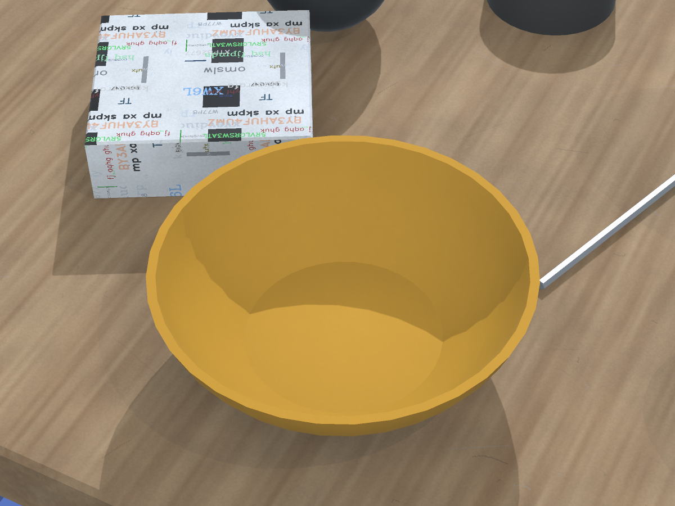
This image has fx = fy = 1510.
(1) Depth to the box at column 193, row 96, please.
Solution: 545 millimeters
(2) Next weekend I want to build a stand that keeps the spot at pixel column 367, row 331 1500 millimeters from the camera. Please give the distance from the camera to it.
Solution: 498 millimeters
